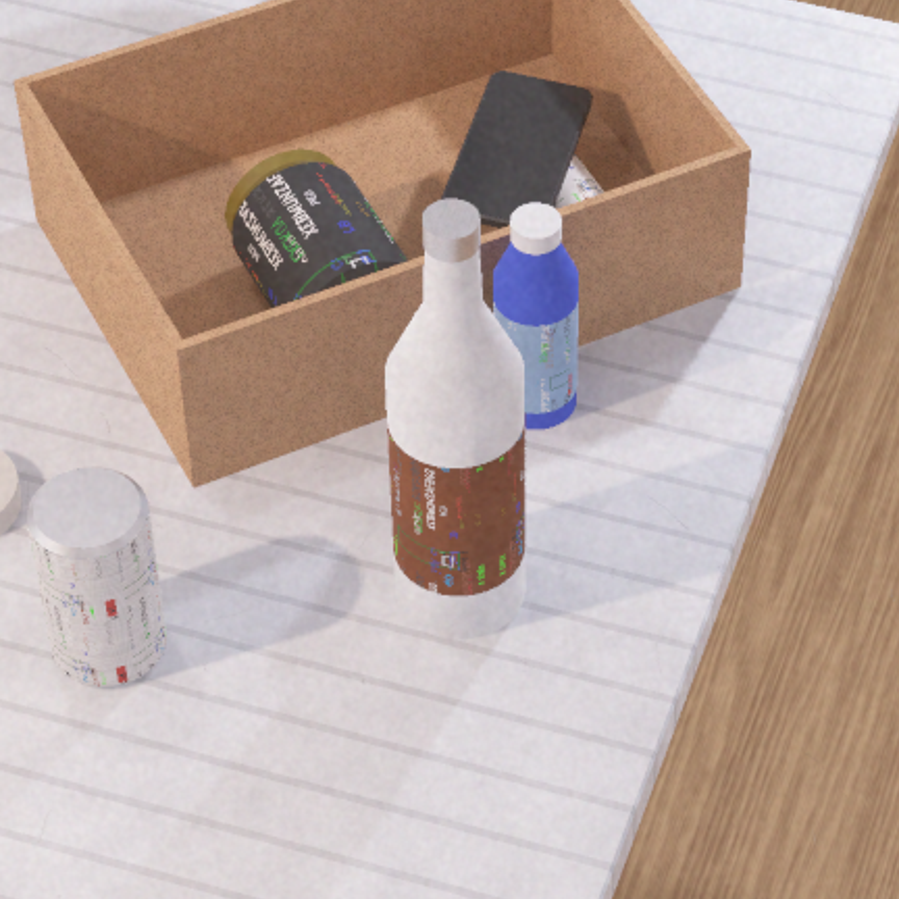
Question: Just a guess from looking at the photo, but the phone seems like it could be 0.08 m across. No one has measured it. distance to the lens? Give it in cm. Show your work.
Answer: Actual span ≈ 6.8 cm
Edges: (469, 132), (567, 168)
Span in pixels = √((567 − 469)² + (168 − 132)²) = 104 px
Focal length ≈ 3070 px
Distance from the camera = focal length × actual span / span in pixels = 3070 × 6.8 / 104 = 200.7 cm
